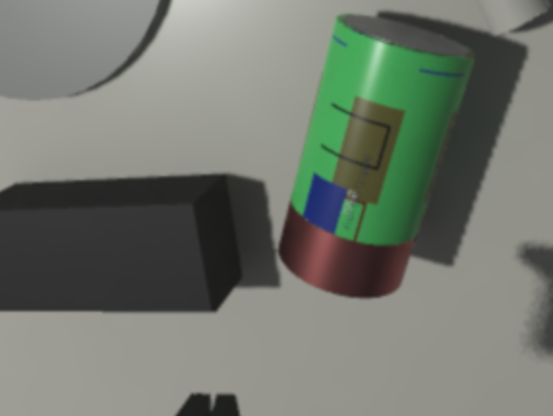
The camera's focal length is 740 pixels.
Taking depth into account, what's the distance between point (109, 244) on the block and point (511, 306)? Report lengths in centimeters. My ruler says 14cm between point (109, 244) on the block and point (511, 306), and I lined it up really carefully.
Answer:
14 centimeters
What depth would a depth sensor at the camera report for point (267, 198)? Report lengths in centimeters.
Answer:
About 26.7 centimeters
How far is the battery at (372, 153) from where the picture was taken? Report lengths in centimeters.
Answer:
About 20.5 centimeters
